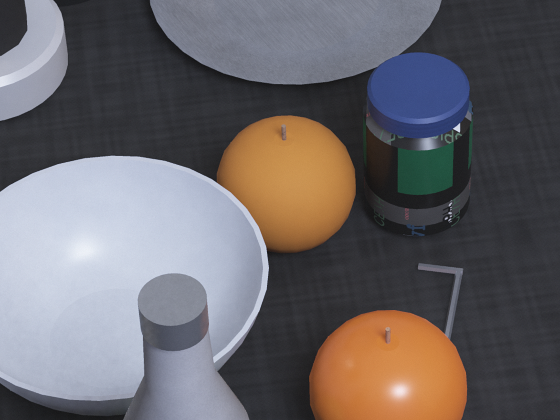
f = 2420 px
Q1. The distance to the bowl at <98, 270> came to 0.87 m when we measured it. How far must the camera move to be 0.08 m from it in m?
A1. 0.79 m

